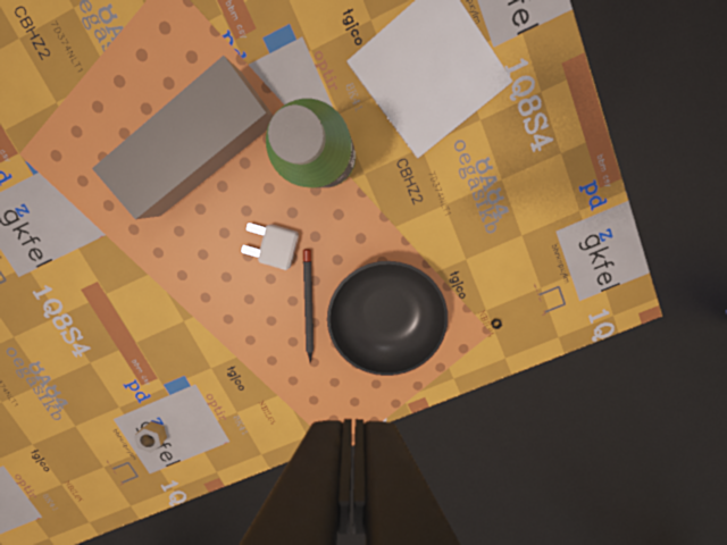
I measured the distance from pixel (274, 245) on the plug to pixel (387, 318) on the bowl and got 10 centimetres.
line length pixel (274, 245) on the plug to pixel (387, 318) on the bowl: 10 centimetres
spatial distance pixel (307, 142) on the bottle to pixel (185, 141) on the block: 12 centimetres
